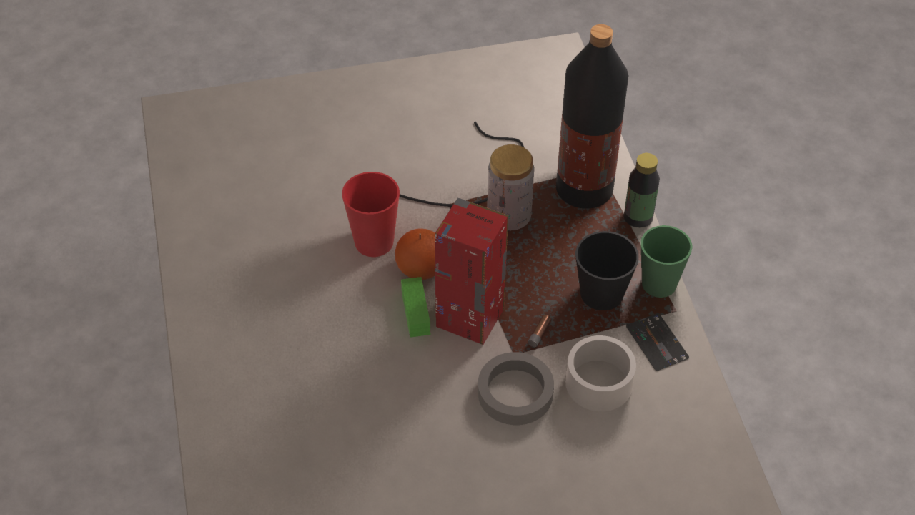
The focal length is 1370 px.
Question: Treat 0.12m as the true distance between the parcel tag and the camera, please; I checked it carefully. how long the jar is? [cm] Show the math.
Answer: Depth: about 199.1 cm
Edge pixels: (508, 229), (512, 144)
Size in pixels = sqrt((512 - 508)^2 + (229 - 144)^2) = 85 px
Physical size = depth * size in pixels / focal length = 199.1 * 85 / 1370 = 12.4 cm
